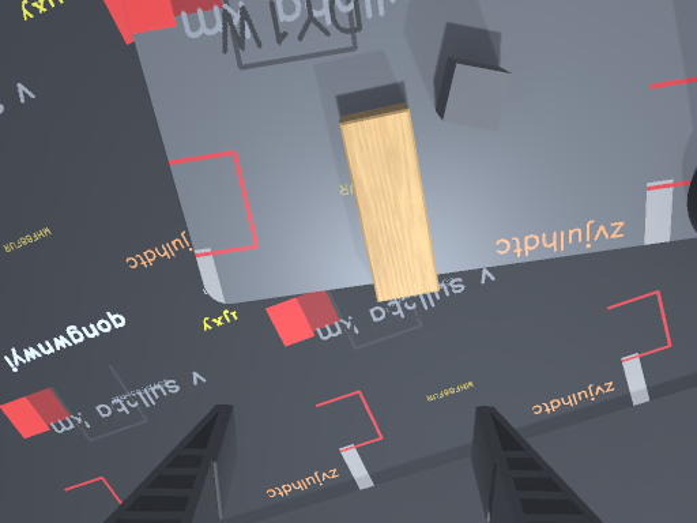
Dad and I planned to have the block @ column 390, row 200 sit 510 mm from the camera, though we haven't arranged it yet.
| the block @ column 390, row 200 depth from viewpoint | 380 mm |
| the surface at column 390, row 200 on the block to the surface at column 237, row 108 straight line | 110 mm |
